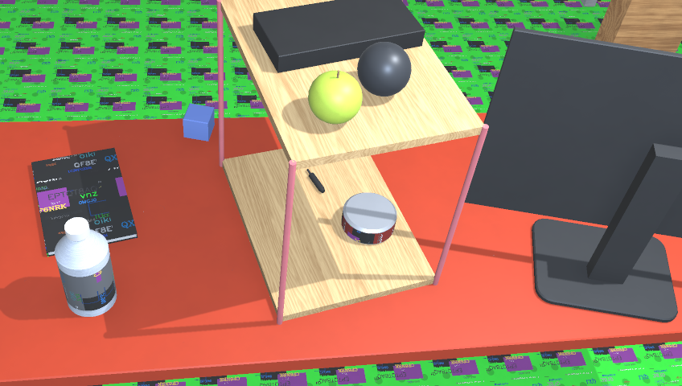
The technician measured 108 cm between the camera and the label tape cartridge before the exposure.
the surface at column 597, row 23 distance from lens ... 323 cm.
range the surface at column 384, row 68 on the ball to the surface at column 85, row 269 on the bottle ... 47 cm.
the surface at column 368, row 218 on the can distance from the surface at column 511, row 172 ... 23 cm.
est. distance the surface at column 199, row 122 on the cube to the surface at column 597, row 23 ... 236 cm.
